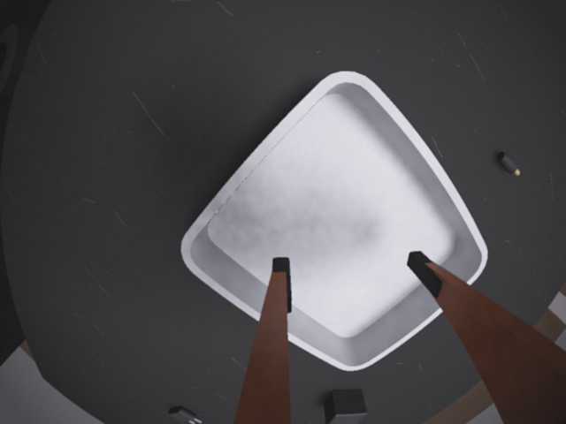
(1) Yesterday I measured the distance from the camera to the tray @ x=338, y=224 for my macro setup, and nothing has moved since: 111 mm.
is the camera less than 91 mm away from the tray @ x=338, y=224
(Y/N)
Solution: N
